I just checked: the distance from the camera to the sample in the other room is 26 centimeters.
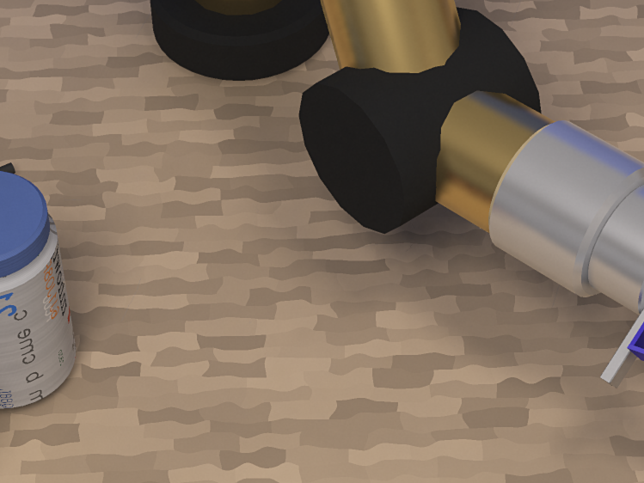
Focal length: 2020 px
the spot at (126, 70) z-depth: 121.7 centimeters
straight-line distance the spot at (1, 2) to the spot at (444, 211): 32.8 centimeters
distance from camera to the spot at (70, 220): 113.1 centimeters
